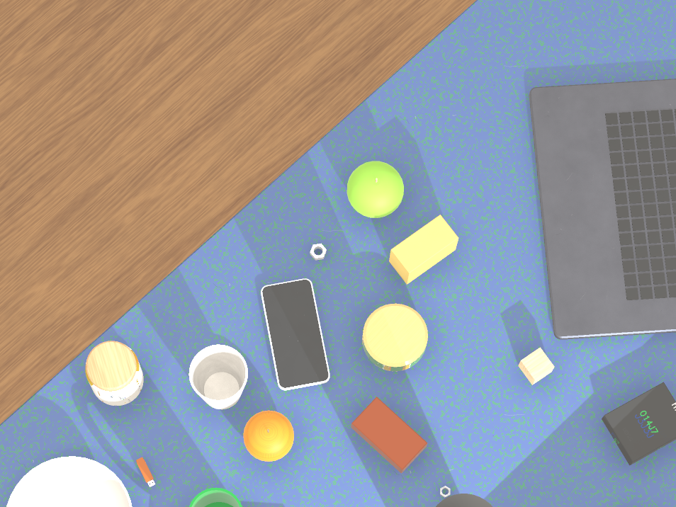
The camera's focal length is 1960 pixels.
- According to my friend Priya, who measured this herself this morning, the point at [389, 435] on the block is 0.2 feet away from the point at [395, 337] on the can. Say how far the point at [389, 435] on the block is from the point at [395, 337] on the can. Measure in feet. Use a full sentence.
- The direct distance between the point at [389, 435] on the block and the point at [395, 337] on the can works out to 0.2 feet.
